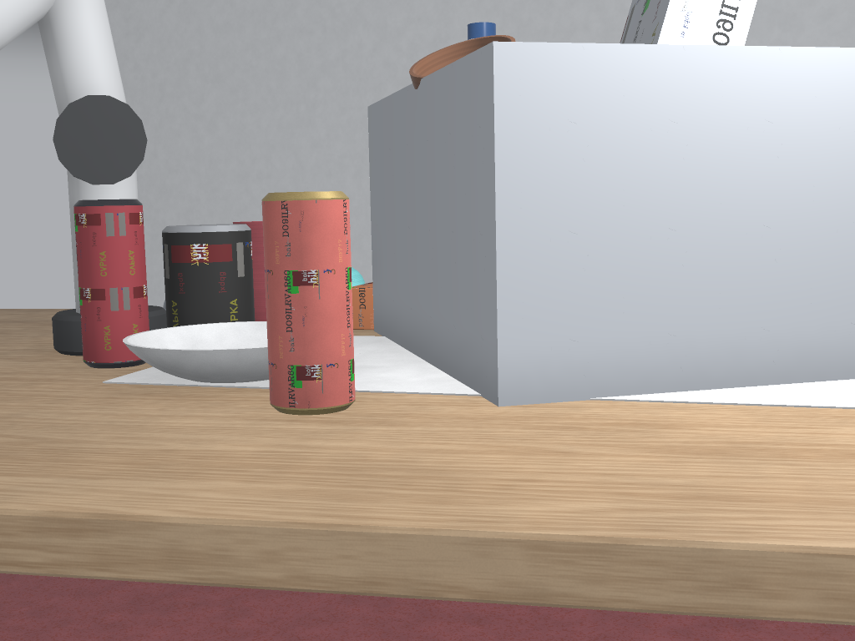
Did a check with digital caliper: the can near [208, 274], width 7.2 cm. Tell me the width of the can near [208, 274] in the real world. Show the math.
Actual size = 7.2 cm (as stated)
So the width is 7.2 cm.
